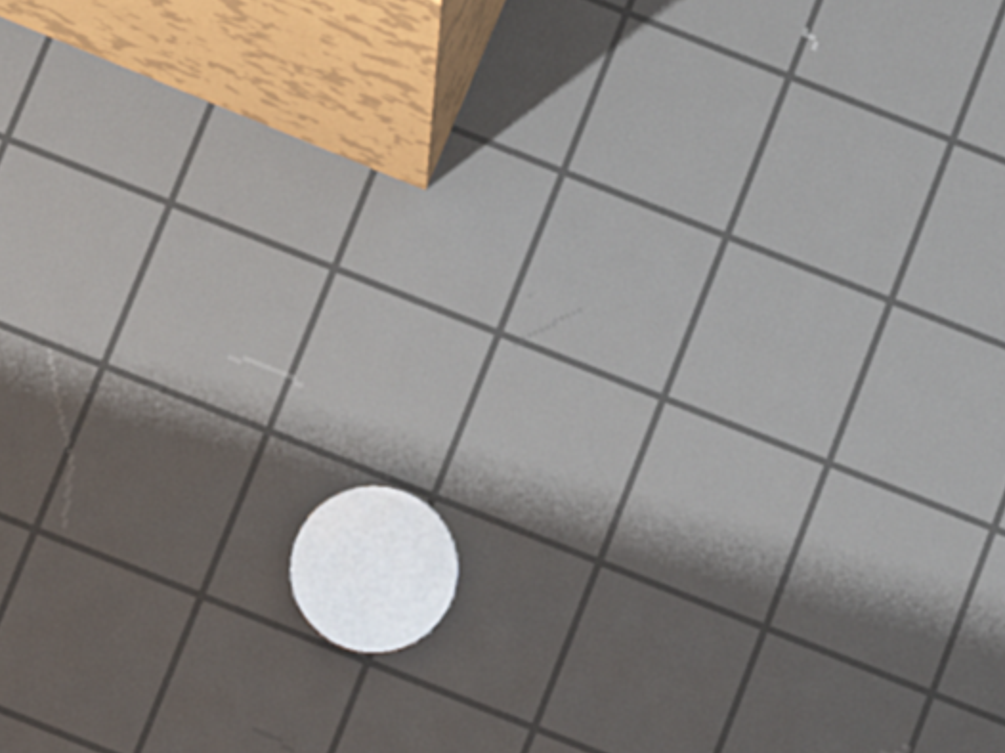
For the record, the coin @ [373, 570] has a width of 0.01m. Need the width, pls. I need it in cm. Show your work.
Actual size: about 1.0 cm (as stated)
Answer: 1.0 cm
